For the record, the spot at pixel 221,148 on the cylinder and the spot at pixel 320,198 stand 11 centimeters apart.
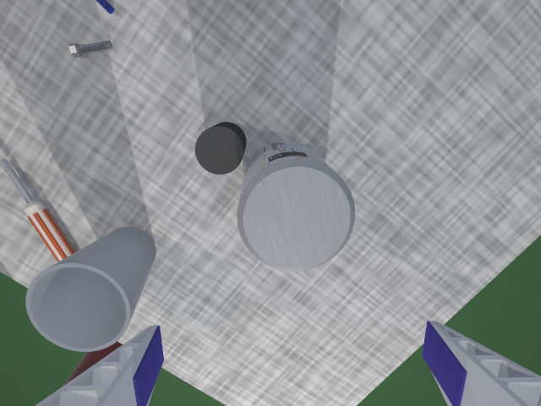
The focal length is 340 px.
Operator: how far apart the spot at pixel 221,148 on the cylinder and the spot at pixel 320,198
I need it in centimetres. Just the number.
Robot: 11
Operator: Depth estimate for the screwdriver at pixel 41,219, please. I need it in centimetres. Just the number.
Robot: 38.7
